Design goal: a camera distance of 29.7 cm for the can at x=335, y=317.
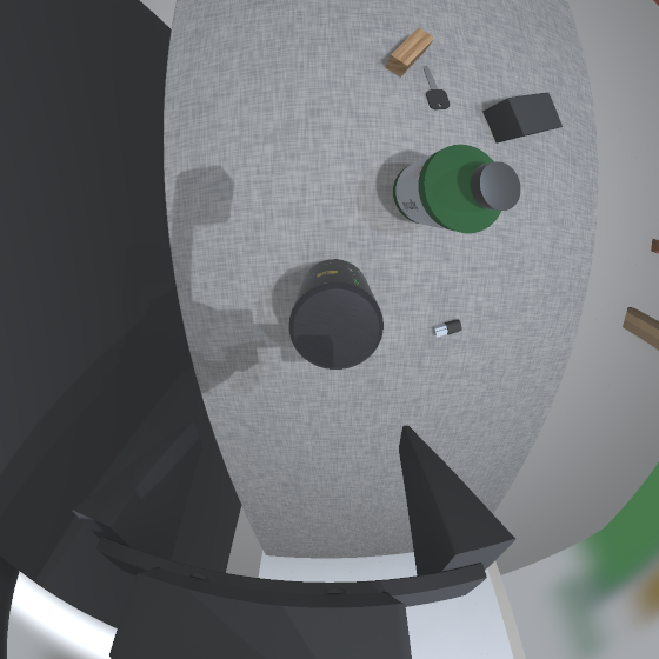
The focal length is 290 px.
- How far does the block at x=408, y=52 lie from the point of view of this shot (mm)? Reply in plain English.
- I'd say 188 millimeters.
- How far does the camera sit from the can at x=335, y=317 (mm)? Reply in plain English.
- 218 millimeters from the camera.
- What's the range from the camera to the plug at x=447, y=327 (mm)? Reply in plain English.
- 327 millimeters.
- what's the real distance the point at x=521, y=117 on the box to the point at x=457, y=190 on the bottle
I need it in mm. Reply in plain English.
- Approximately 162 millimeters.
